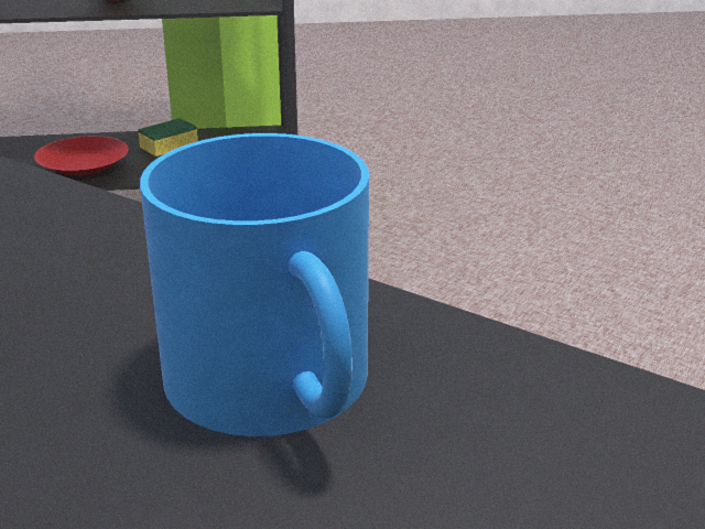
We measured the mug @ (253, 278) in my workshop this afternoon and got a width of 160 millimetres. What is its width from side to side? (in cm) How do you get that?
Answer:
Real size = 16.0 cm (your figure)
So the width is 16.0 cm.
